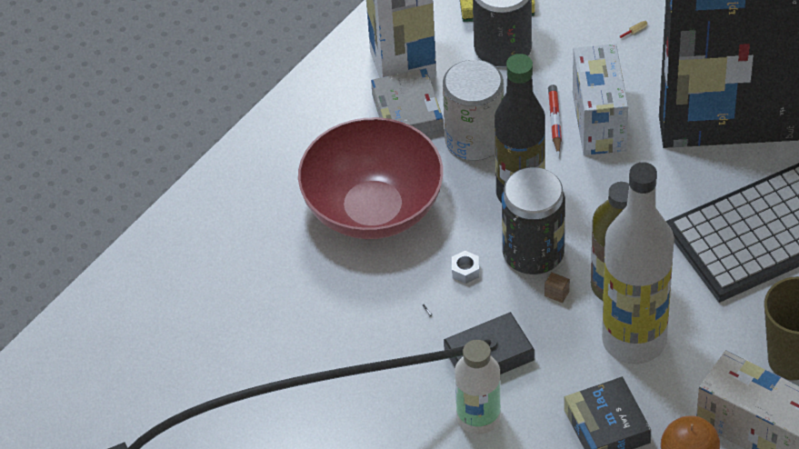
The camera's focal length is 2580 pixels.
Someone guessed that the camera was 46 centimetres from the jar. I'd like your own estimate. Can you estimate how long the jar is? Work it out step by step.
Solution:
Depth ≈ 302.8 cm
Edges: (533, 167), (533, 274)
Size in pixels = 274 - 167 = 107 px
Real size = depth × size in pixels / focal length = 302.8 × 107 / 2580 = 12.6 cm
